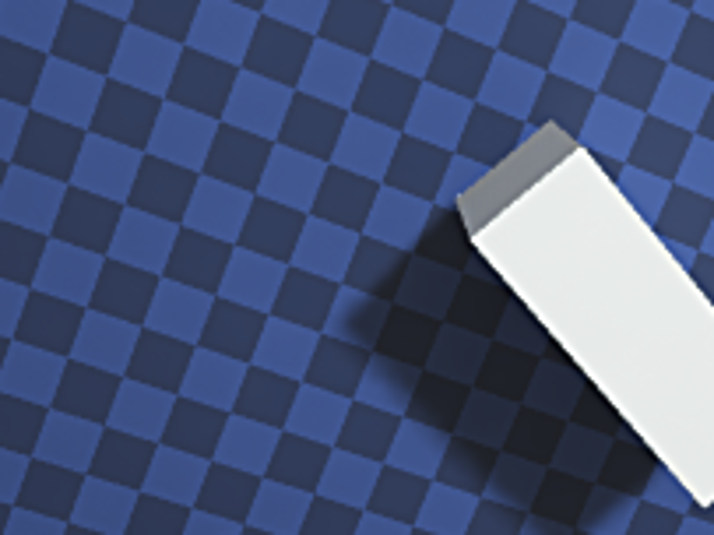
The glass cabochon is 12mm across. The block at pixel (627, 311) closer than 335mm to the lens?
Yep
